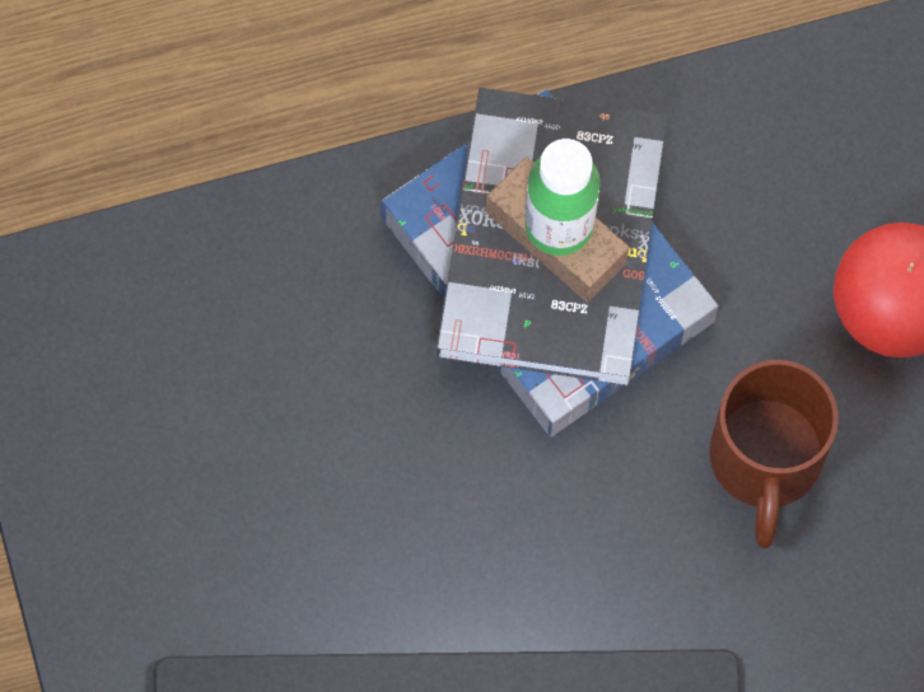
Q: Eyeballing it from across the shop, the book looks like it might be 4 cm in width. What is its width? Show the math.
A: Distance ~ 224.5 cm
Edges: (458, 222), (646, 250)
Apparent size = sqrt((646 - 458)**2 + (250 - 222)**2) = 190 px
Focal length ~ 3600 px
Real size = distance * apparent size / focal length = 224.5 * 190 / 3600 = 11.8 cm
